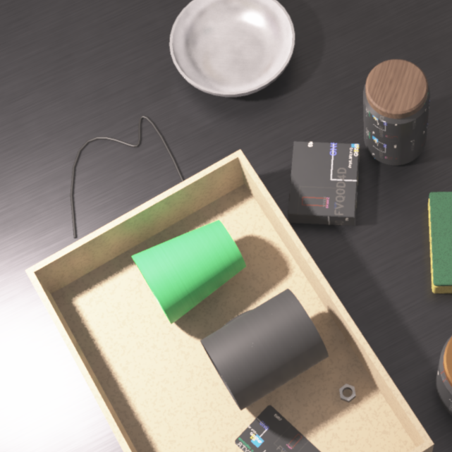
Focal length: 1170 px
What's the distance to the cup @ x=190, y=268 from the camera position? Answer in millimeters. 1223
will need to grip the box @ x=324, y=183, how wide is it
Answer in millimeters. 75
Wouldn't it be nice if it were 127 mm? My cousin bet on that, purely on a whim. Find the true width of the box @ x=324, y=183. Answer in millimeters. 75
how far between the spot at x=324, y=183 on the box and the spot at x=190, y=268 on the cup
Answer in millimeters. 188
